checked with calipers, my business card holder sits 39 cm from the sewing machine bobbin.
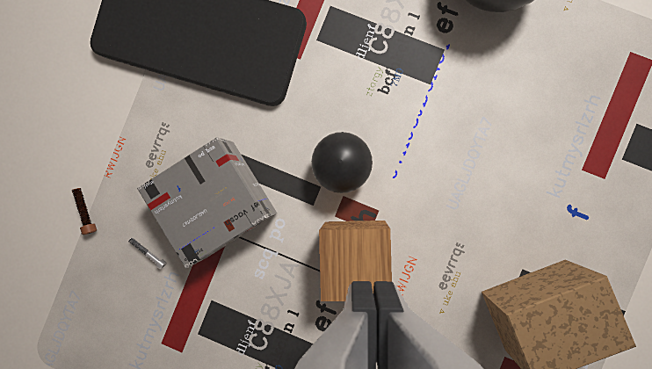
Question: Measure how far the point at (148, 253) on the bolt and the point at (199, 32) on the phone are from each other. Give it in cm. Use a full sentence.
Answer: Measured point to point, the point at (148, 253) on the bolt and the point at (199, 32) on the phone are 16 cm apart.

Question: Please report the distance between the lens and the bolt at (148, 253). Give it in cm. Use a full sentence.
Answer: The range from the camera to the bolt at (148, 253) is 27 cm.

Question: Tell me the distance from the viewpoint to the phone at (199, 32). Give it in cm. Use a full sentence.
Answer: The phone at (199, 32) sits 26 cm from the camera.

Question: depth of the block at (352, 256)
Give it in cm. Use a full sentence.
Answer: The scene depth at the block at (352, 256) is 22 cm.

